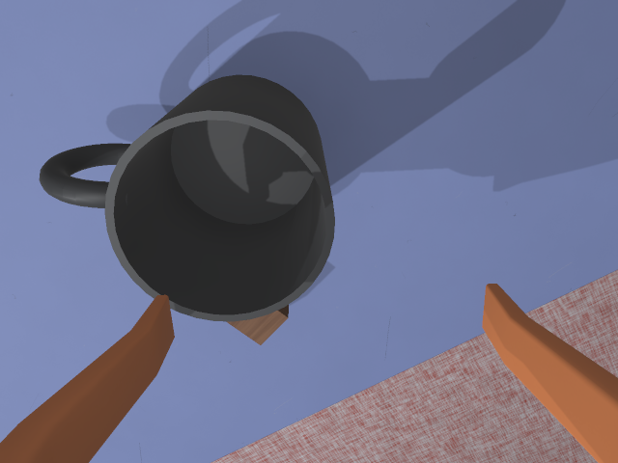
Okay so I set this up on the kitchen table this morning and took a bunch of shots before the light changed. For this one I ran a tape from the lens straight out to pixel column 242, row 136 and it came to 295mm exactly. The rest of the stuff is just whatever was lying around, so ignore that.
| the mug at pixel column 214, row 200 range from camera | 310mm |
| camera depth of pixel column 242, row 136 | 295mm |
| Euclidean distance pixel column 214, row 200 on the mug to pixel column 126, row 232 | 96mm |
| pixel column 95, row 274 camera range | 334mm |
